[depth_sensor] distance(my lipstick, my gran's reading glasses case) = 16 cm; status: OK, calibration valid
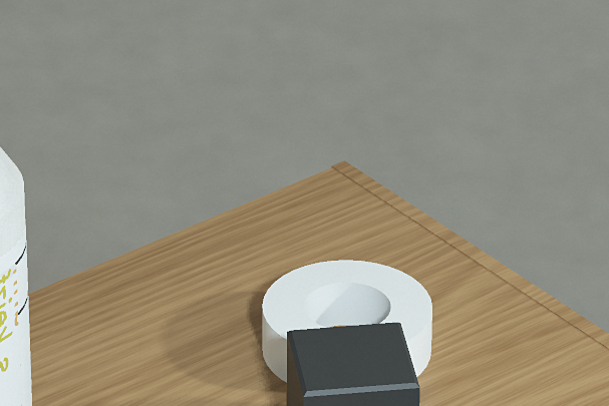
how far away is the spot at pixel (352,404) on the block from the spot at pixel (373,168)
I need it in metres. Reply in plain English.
2.48m or so.

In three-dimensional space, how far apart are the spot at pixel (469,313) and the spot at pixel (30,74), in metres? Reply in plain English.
2.54m

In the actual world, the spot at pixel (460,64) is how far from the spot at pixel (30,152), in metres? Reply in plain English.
I'd say 0.45m.

